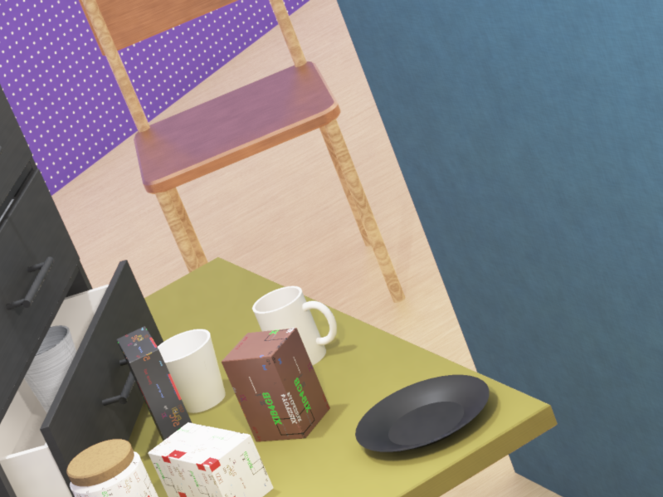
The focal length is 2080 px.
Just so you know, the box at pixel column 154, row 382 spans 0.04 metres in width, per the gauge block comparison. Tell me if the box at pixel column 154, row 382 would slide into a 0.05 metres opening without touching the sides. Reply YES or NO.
YES
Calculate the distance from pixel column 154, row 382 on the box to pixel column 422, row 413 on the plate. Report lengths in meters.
0.32 metres
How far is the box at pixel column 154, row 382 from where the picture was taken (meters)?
2.44 metres
